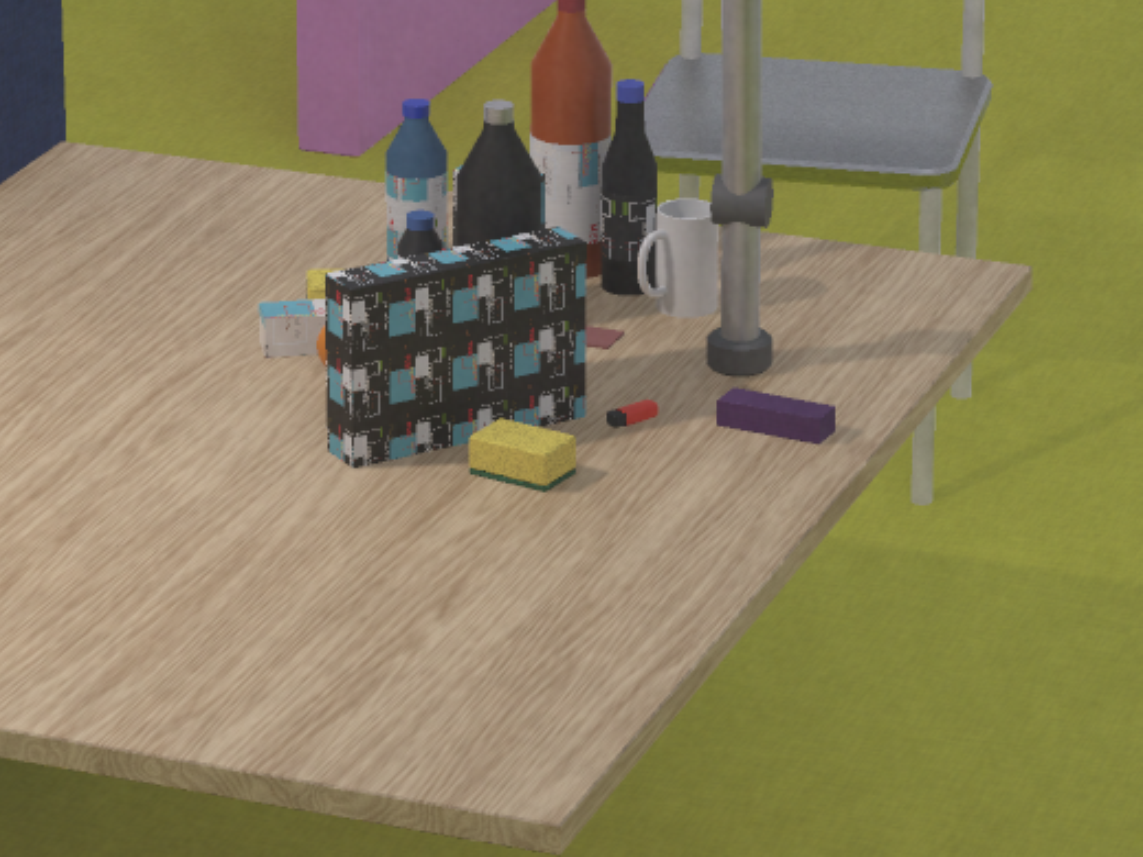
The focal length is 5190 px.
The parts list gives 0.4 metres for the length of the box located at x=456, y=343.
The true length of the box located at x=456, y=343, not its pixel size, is 0.4 metres.
